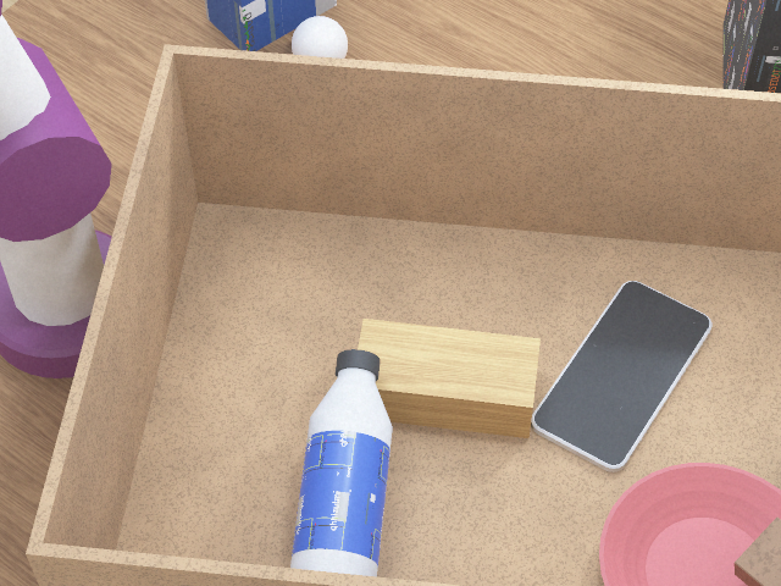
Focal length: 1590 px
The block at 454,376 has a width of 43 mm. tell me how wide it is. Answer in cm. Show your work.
Physical size ≈ 4.3 cm, as given
There's nothing to calculate: the width is 4.3 cm.
